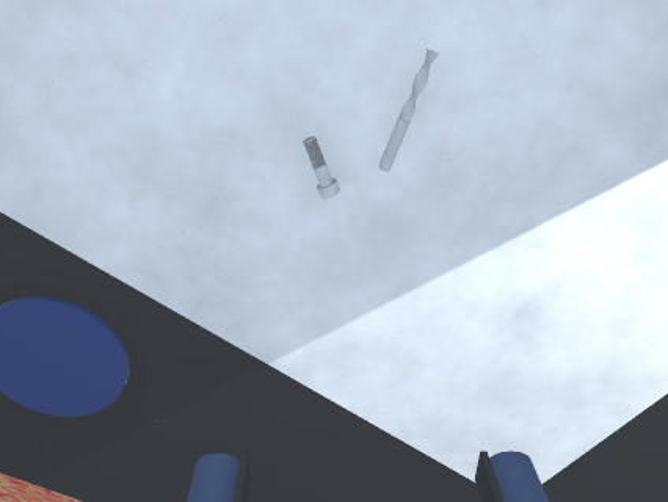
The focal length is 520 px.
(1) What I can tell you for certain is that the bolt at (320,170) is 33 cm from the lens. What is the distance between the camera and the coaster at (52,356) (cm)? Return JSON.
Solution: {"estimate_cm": 40.3}
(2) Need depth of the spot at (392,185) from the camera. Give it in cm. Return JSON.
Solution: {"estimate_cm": 34.9}
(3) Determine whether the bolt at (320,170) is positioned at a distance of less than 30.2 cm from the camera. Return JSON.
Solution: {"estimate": false}
